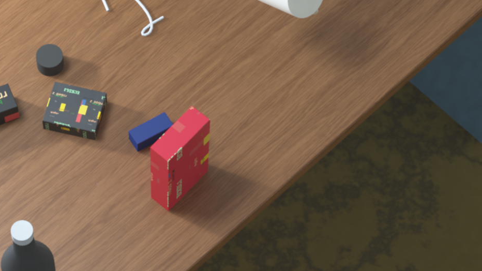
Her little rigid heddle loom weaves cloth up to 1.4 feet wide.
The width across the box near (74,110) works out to 0.3 feet.
